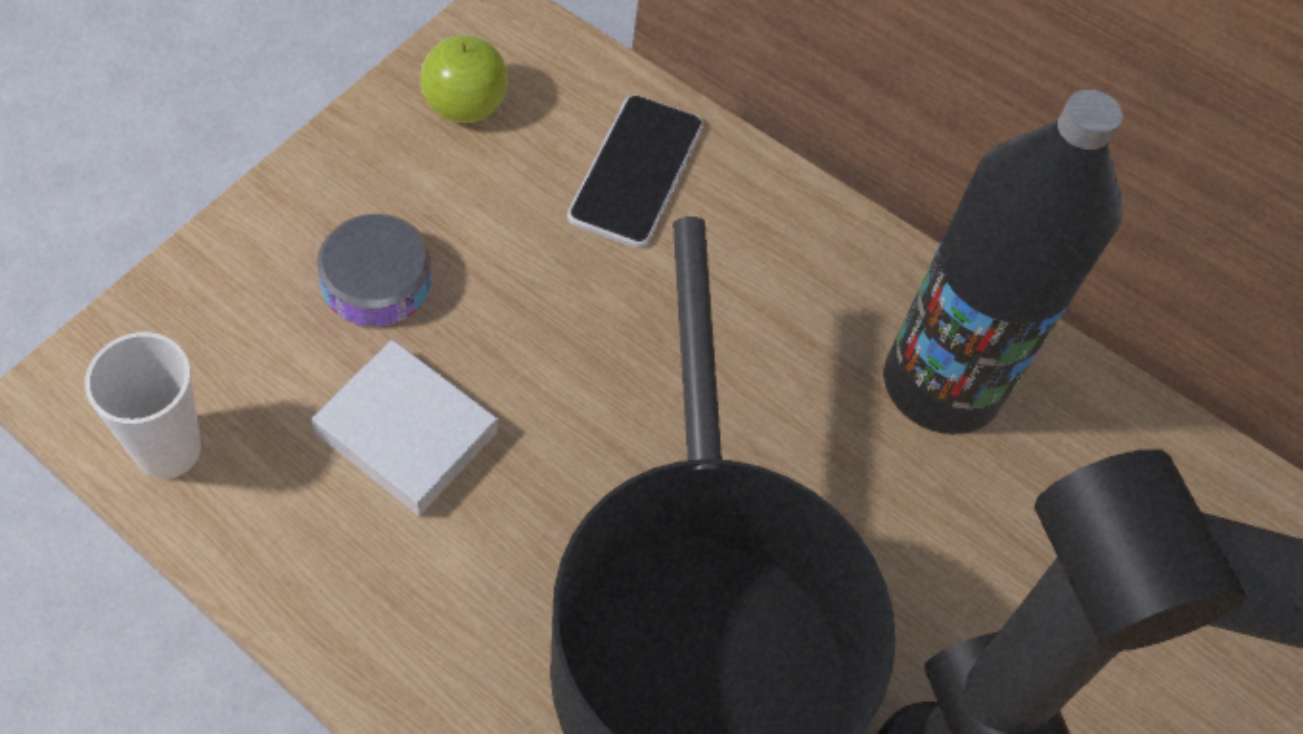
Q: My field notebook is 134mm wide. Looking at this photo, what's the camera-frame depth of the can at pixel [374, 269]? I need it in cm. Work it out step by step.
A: Actual size ≈ 8.3 cm
Edges: (319, 270), (430, 270)
Size in pixels = 430 - 319 = 111 px
Focal length ≈ 1430 px
Depth = focal length * actual size / size in pixels = 1430 * 8.3 / 111 = 106.9 cm
